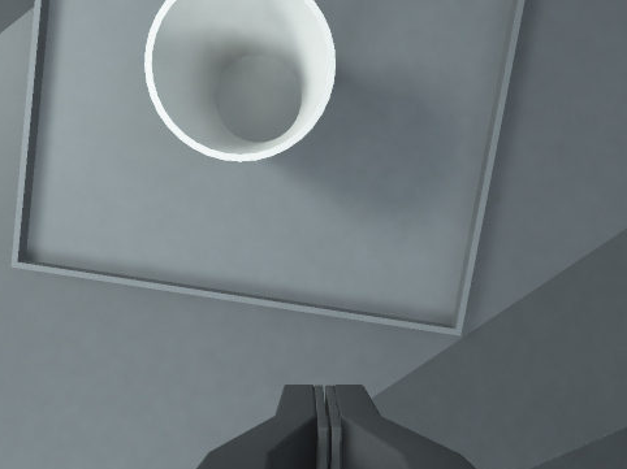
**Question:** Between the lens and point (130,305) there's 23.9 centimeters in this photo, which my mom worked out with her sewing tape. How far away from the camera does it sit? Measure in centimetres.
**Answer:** 23.9 centimeters

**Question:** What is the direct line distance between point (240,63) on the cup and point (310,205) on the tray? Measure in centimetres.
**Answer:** 7.9 centimeters

